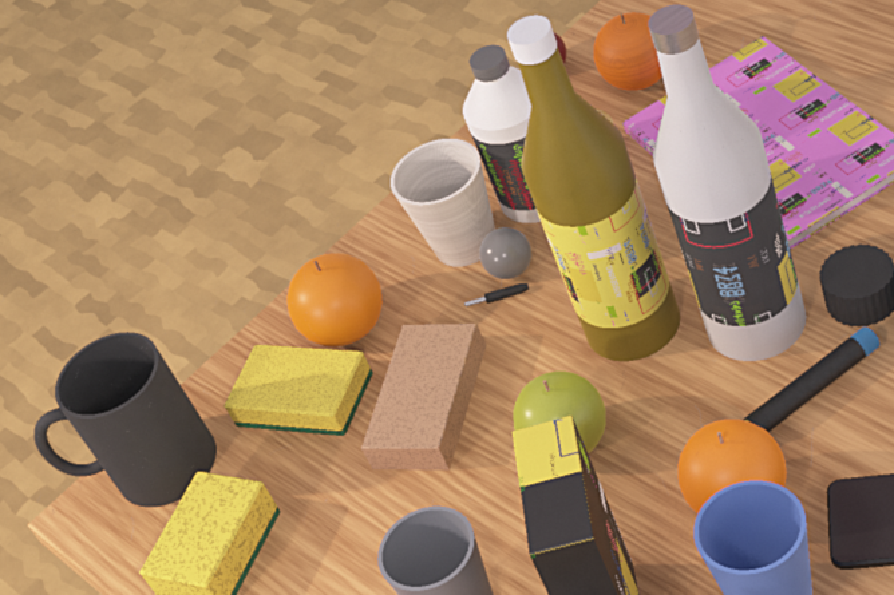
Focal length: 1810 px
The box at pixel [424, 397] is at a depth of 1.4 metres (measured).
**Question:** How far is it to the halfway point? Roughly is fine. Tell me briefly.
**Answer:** That comes to 0.7 metres.

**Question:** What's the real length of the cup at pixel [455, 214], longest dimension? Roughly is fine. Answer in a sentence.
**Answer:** The overall length of the cup at pixel [455, 214] works out to 0.1 metres.

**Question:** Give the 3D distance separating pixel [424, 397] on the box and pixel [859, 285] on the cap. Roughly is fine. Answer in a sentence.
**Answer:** As the crow flies, pixel [424, 397] on the box to pixel [859, 285] on the cap is 0.3 metres.

